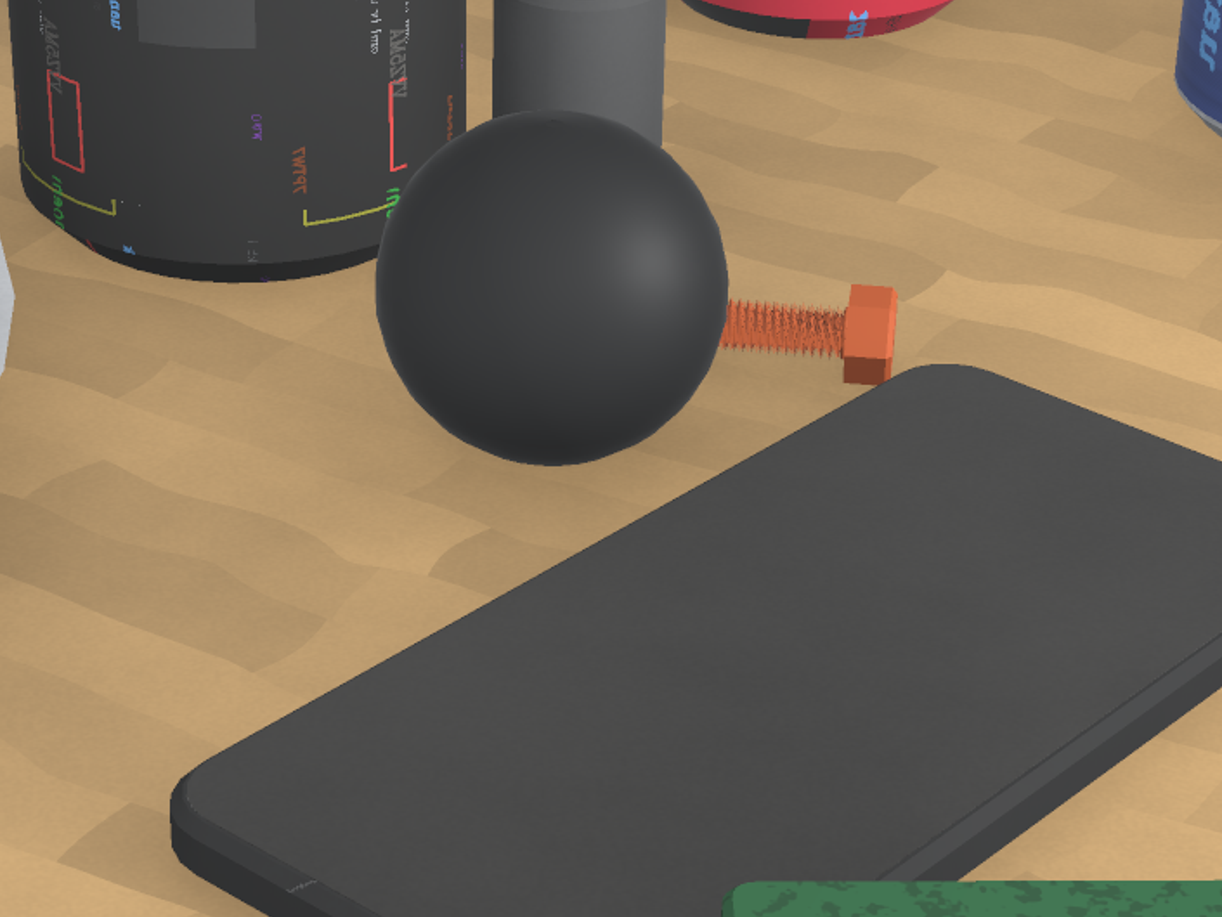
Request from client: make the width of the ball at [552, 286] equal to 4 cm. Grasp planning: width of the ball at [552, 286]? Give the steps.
Distance from the camera ≈ 46.2 cm
Endpoints: (377, 287), (727, 287)
Span in the image = 727 - 377 = 350 px
Focal length ≈ 3460 px
True span = distance from the camera × span in the image / focal length = 46.2 × 350 / 3460 = 4.7 cm
